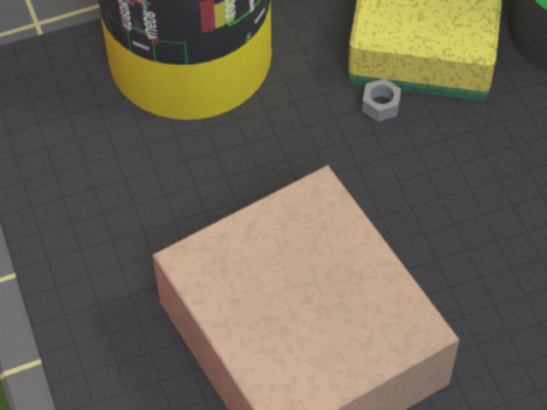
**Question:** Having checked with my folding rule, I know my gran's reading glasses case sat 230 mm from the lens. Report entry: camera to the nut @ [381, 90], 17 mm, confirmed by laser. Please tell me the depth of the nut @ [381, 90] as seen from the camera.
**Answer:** 17 mm can't be right. It looks like about 643 mm.

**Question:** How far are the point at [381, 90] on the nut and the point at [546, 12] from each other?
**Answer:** around 82 mm

